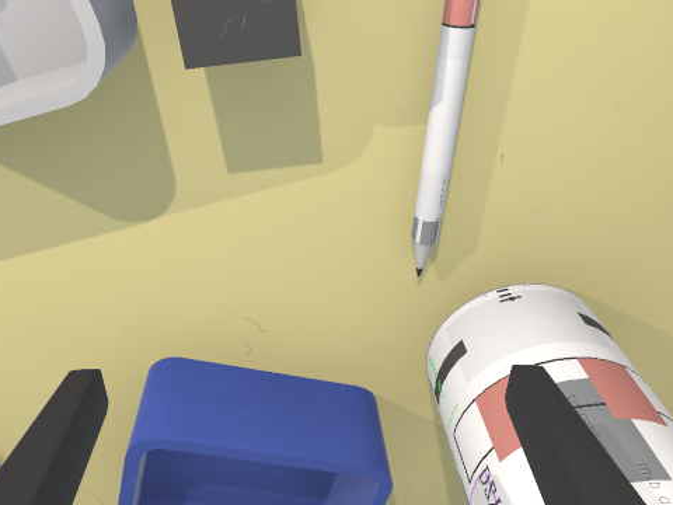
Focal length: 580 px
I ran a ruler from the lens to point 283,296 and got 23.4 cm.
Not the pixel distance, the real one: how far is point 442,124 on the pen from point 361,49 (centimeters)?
From point 442,124 on the pen to point 361,49 it is 3.6 cm.
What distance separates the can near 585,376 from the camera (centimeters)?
Along the camera's viewing axis, the can near 585,376 is 19.1 cm out.
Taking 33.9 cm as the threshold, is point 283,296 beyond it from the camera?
no
